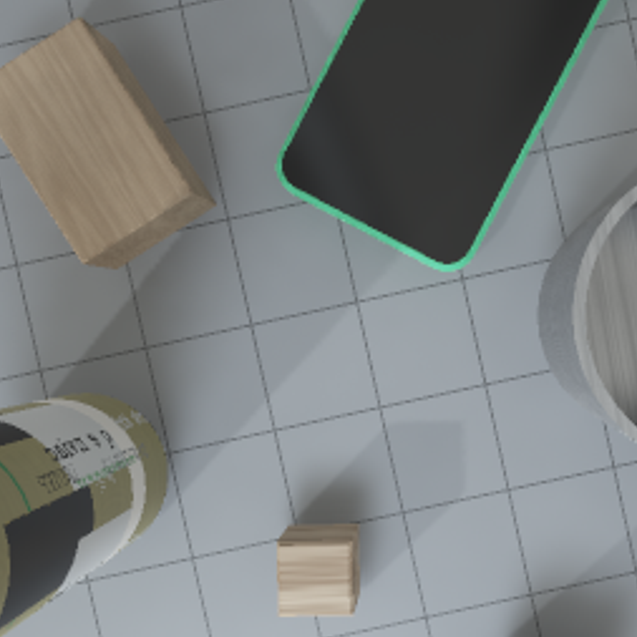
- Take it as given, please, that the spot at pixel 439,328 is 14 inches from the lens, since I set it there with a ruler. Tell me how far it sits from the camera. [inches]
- 14 inches
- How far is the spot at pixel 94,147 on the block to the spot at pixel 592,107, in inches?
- 7.8 inches
